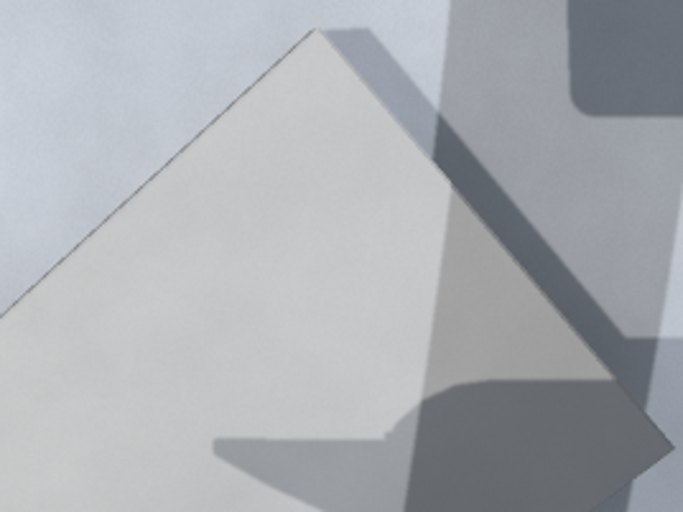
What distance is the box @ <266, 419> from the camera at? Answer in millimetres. 188 millimeters
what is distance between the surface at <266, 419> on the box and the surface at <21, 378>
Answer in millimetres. 57 millimeters
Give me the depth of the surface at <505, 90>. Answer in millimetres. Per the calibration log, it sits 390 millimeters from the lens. 390 millimeters
